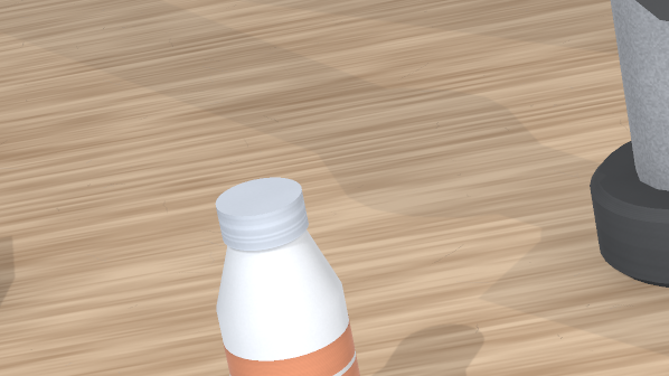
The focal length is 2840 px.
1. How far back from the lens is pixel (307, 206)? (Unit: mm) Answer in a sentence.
Its depth is about 1265 millimetres.
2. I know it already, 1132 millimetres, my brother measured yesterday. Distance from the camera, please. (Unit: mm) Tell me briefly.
1132 millimetres, as you mentioned.
